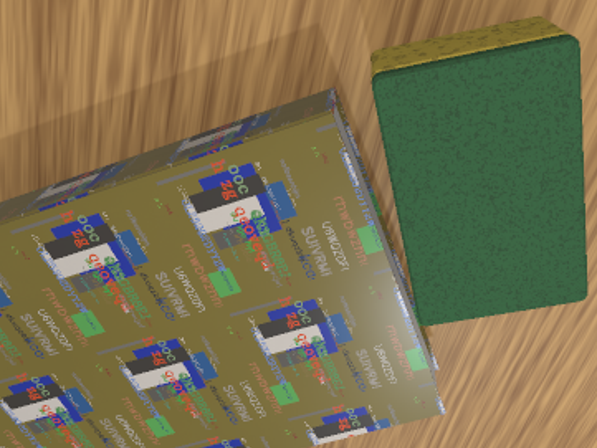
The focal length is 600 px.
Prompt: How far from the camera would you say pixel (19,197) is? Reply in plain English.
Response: Roughly 25 cm from the viewpoint.

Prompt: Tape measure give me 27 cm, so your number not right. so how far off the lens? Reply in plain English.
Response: It's 27 cm, as stated.

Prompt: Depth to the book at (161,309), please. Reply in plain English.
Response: Depth: 25.6 cm.

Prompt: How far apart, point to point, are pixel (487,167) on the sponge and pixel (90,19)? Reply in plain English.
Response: 15.7 cm

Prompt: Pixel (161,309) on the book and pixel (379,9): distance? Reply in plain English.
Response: I get 14.9 cm.

